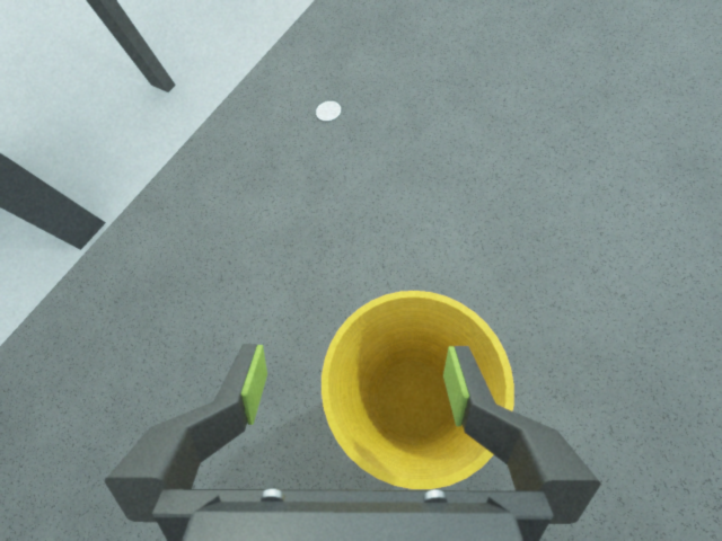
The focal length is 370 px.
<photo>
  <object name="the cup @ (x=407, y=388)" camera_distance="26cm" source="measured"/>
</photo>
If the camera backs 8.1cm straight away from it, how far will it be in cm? 34.1cm
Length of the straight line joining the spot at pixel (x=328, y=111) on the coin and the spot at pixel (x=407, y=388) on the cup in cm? About 27.7cm
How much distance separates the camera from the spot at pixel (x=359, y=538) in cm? About 6.8cm
